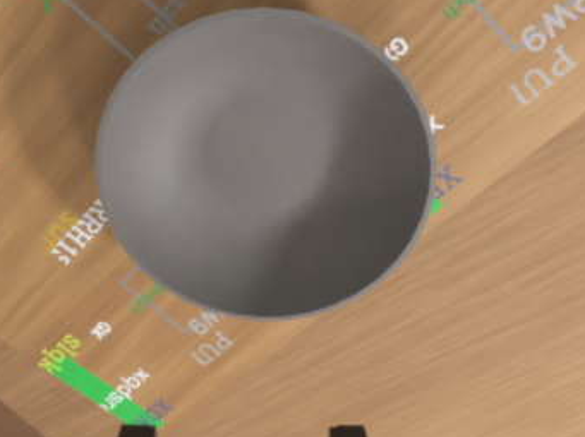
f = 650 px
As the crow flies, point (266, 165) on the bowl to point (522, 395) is 237 millimetres.
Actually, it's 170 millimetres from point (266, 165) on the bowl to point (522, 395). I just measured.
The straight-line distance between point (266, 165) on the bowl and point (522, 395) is 170 millimetres.
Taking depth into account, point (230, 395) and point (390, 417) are 81 millimetres apart.
